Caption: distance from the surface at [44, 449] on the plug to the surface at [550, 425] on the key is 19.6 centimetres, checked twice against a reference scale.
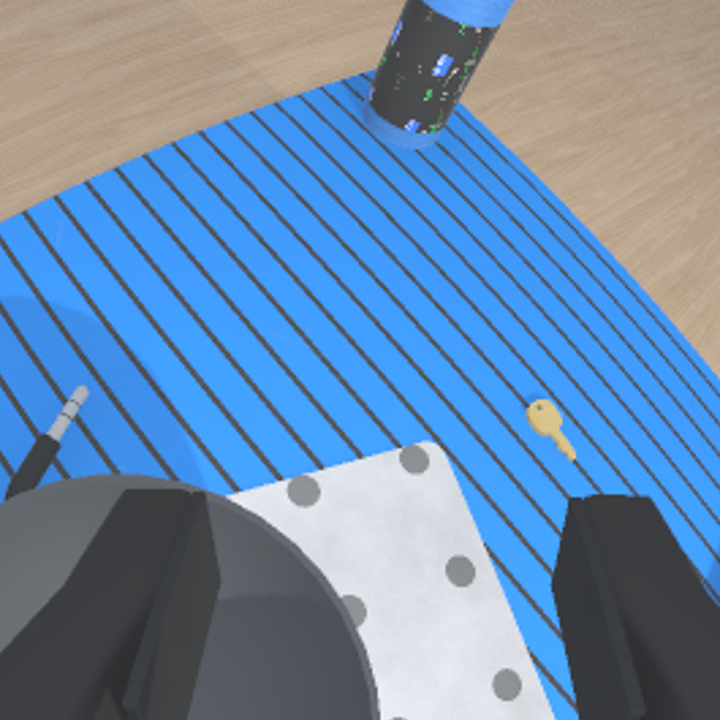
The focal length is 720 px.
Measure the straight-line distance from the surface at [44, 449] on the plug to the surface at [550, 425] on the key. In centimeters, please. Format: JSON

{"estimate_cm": 19.6}

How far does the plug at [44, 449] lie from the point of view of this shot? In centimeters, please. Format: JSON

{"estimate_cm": 22}

